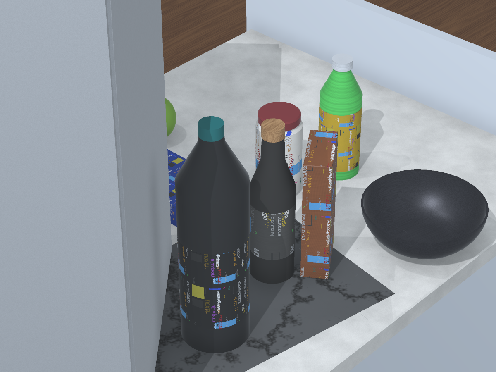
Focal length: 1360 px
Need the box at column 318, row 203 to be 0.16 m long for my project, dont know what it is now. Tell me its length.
0.2 m.
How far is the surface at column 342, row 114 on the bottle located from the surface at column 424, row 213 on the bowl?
~0.18 m
